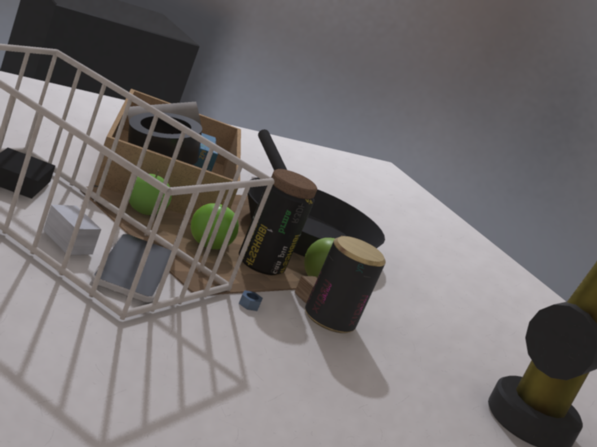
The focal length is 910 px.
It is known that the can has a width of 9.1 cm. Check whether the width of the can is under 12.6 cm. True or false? True
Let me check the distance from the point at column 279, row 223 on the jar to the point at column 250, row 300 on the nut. 16.9 cm
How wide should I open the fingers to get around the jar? 7.7 cm
